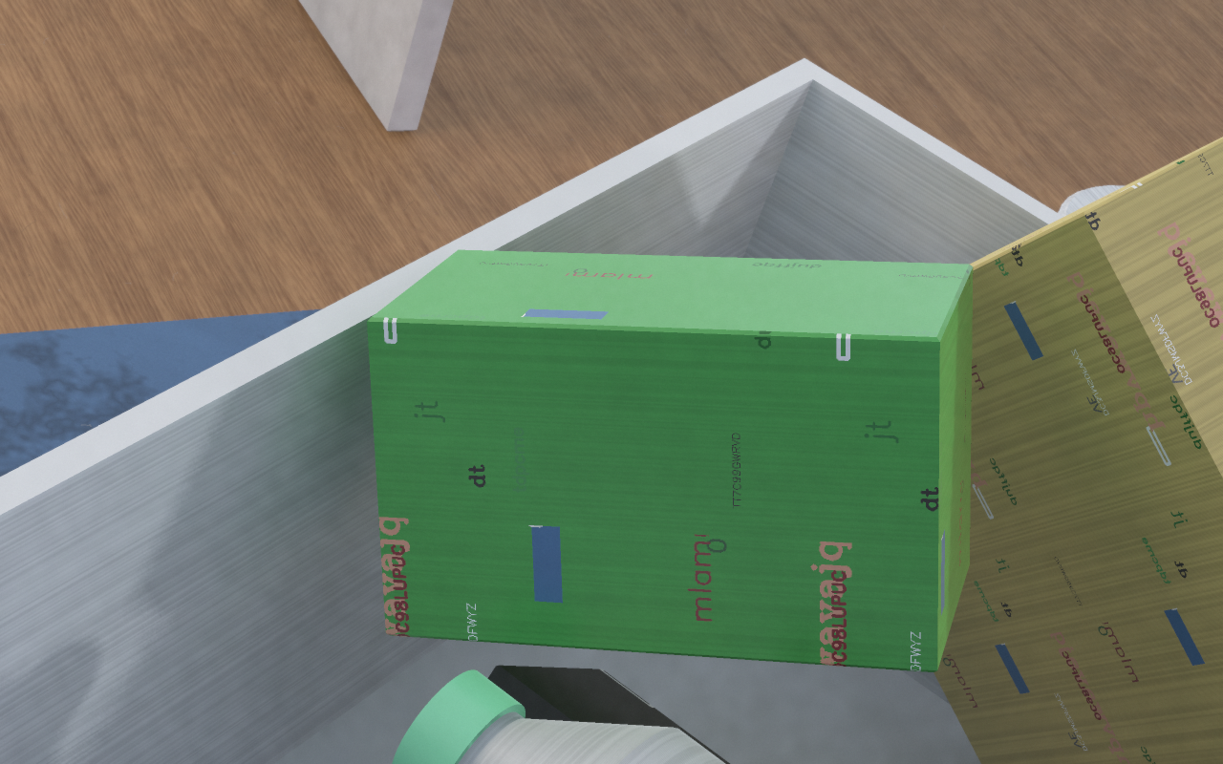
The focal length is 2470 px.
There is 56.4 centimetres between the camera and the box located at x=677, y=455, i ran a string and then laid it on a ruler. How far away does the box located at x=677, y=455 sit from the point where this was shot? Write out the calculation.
Distance ≈ 56.4 cm (given)
There's nothing to calculate: the depth is 56.4 cm.
